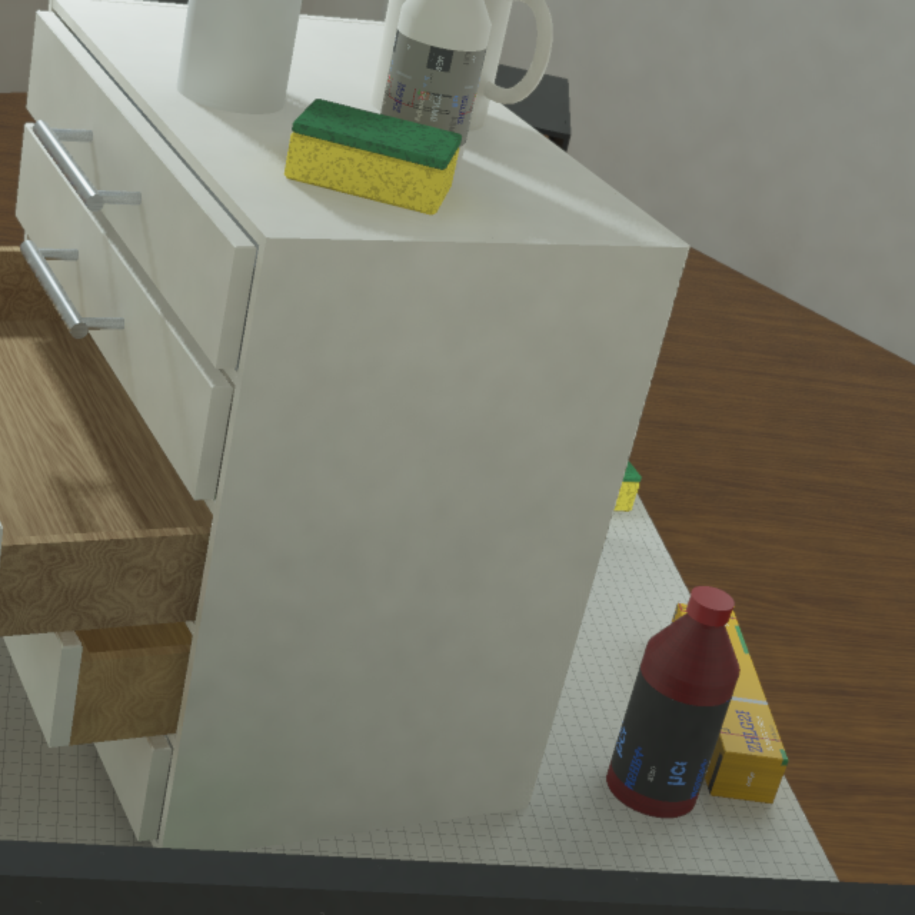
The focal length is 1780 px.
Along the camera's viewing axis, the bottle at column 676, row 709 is 120.9 centimetres out.
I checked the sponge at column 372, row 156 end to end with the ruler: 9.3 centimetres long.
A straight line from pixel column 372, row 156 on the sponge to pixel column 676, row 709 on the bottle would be 45.1 centimetres long.
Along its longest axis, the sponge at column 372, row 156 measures 9.3 centimetres.
